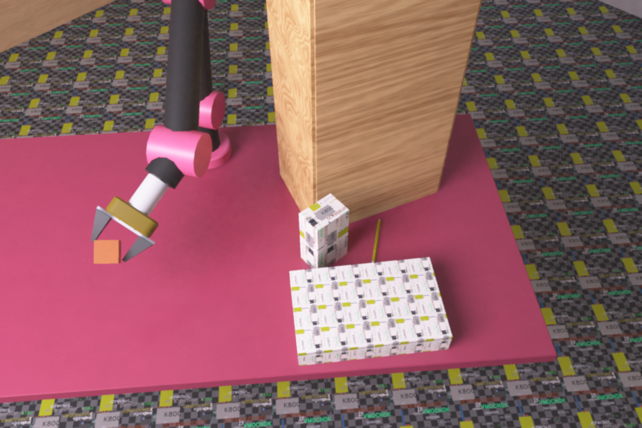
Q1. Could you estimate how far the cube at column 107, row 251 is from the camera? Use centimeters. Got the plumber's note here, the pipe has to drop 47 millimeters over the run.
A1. 112.6

